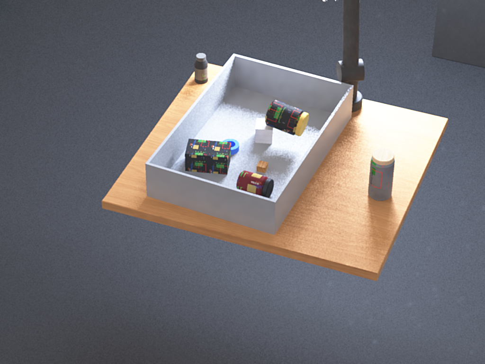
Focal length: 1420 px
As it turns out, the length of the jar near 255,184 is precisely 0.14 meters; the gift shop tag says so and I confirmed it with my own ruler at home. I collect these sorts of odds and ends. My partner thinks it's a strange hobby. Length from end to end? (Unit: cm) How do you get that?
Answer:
True size = 14.0 cm (from the question)
Answer: 14.0 cm
